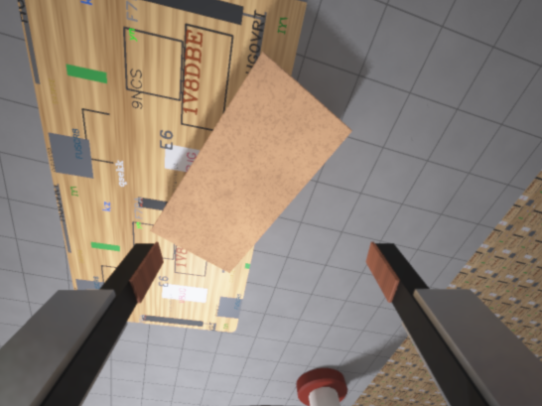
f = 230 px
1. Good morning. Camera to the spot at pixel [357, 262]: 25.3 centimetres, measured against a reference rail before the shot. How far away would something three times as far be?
75.9 centimetres.
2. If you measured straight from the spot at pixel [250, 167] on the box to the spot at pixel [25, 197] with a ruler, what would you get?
20.8 centimetres.
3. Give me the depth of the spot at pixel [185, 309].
27 centimetres.
